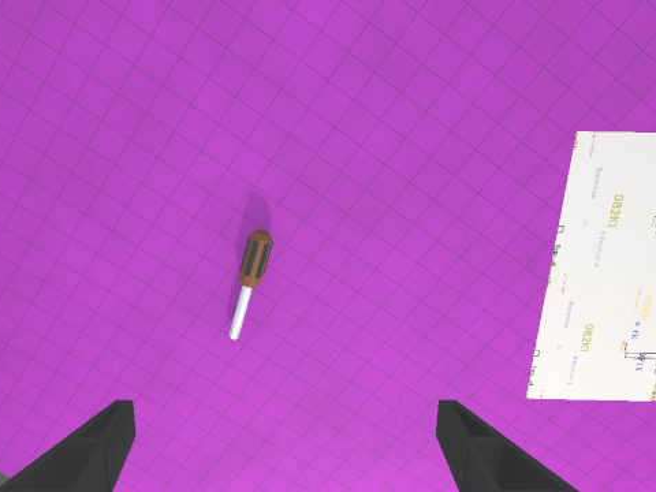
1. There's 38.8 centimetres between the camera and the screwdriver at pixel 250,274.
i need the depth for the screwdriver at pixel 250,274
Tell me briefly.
Based on your figure, 38.8 centimetres.
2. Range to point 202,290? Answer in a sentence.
It's 40.8 centimetres away.
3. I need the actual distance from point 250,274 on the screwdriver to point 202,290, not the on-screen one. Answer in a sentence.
It comes to 4.6 centimetres.
